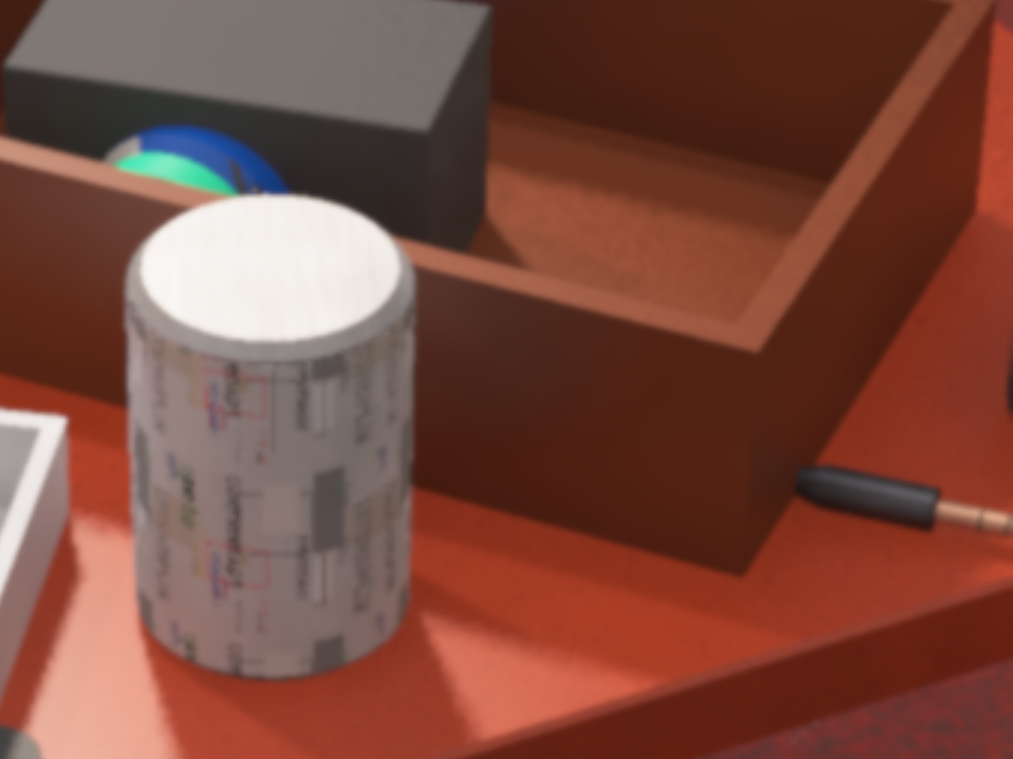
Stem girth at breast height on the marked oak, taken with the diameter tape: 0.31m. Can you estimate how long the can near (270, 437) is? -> 0.13m
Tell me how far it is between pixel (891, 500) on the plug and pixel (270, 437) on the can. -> 0.2m
